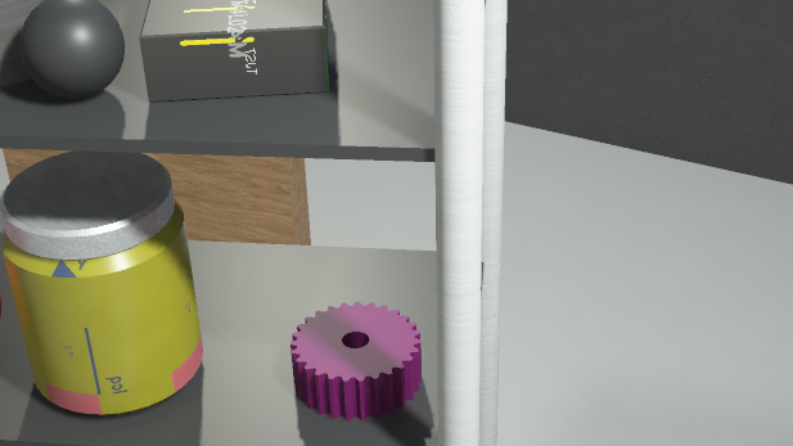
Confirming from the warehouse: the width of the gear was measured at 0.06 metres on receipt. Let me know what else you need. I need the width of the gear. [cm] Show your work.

Physical size = 6.0 cm (given)
Answer: 6.0 cm
